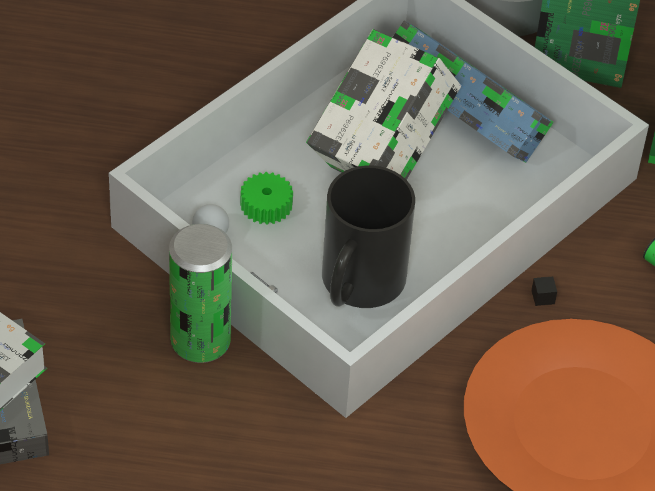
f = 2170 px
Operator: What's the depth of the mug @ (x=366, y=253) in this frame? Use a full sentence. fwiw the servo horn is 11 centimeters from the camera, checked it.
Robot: Along the camera's viewing axis, the mug @ (x=366, y=253) is 189 centimeters out.
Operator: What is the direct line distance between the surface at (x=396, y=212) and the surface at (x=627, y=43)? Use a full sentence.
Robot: The vector from the surface at (x=396, y=212) to the surface at (x=627, y=43) has a length of 32 centimeters.
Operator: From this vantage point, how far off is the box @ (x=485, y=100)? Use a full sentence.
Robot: The camera is separated from the box @ (x=485, y=100) by 206 centimeters.
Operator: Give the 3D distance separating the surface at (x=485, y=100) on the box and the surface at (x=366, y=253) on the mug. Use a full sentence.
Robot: Measured in 3D, the distance from the surface at (x=485, y=100) on the box to the surface at (x=366, y=253) on the mug is 25 centimeters.
